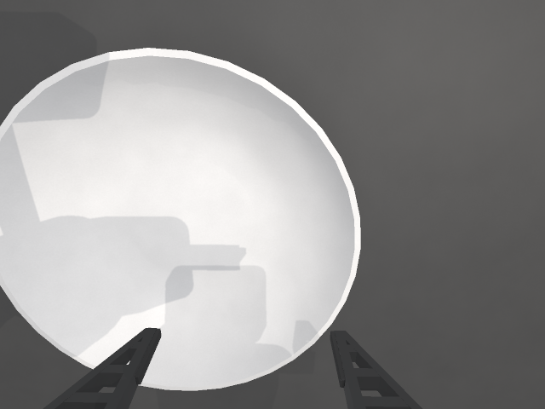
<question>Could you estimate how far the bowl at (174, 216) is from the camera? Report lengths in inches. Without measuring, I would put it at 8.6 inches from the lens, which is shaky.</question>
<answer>It's 8.2 inches away.</answer>
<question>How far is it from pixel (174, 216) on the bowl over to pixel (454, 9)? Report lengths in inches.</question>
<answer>Roughly 7.6 inches.</answer>
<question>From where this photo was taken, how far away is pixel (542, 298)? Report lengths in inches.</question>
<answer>That's 9.4 inches.</answer>
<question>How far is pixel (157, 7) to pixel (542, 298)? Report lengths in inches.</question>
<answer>It's about 12.2 inches.</answer>
